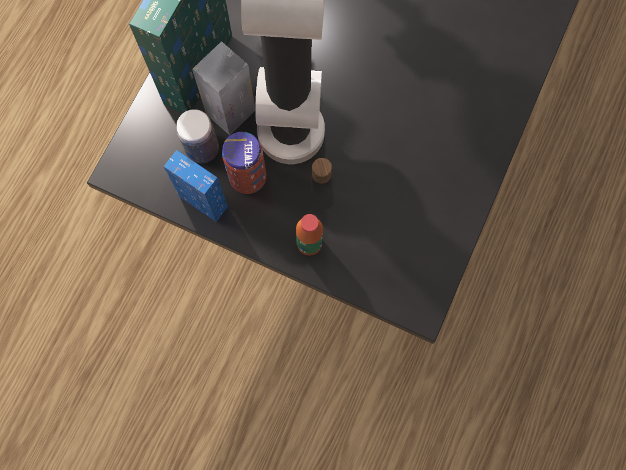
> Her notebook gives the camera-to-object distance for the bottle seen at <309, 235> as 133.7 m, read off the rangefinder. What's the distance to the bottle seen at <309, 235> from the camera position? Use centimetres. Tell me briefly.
That 133.7 m doesn't fit this picture. I'd estimate 133.7cm.
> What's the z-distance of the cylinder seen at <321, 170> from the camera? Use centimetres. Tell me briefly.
Estimated at 145.2cm.
